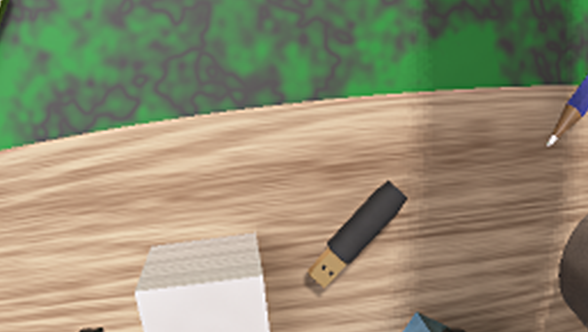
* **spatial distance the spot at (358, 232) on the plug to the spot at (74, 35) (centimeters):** 11.9
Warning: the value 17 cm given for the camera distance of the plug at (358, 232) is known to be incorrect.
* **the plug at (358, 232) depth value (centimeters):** 18
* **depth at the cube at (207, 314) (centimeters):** 15.1
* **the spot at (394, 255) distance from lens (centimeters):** 19.6
